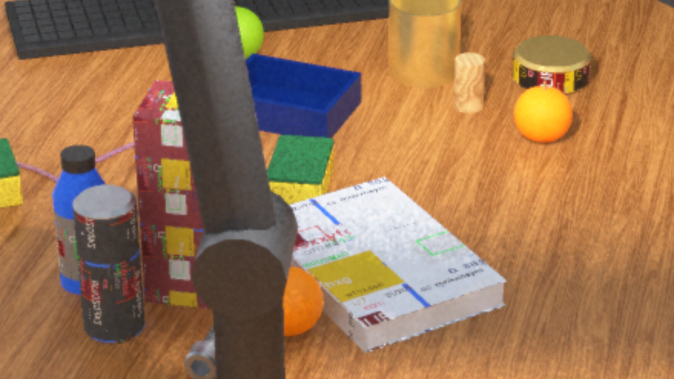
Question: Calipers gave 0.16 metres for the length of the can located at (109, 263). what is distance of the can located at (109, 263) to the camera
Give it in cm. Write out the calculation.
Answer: Real span: about 16.0 cm (your figure)
Edges: (102, 186), (116, 342)
Span in pixels = sqrt((116 - 102)^2 + (342 - 186)^2) = 157 px
Focal length: about 1970 px
Distance = focal length * real span / span in pixels = 1970 * 16.0 / 157 = 200.8 cm
